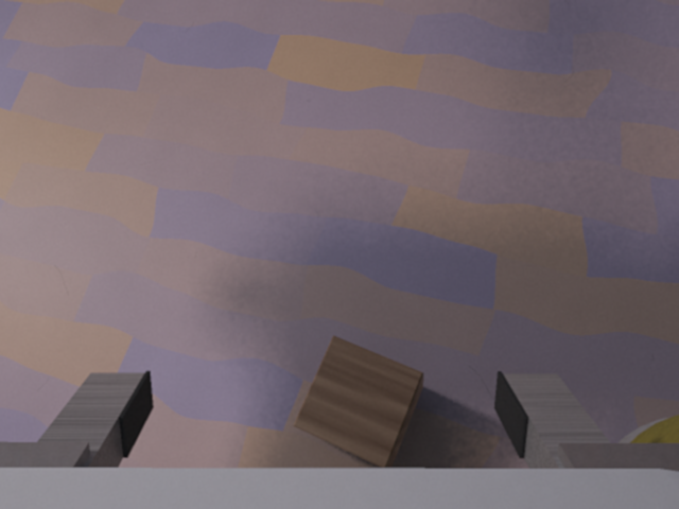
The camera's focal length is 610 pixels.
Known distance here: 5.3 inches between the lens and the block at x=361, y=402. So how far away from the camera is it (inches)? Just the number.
5.3
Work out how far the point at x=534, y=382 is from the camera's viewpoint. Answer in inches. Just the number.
4.2
